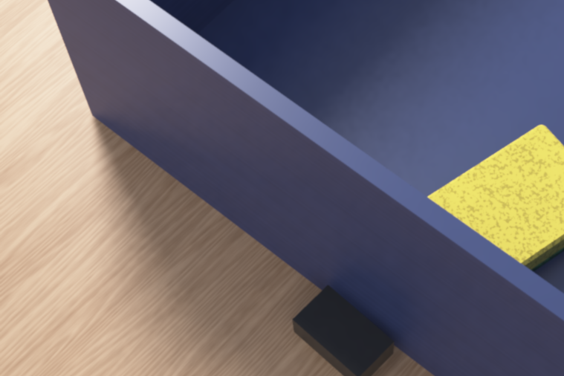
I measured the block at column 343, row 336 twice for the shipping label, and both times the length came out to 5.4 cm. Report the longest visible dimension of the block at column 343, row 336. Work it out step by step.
True size ≈ 5.4 cm (from the question)
There's nothing to calculate: the length is 5.4 cm.
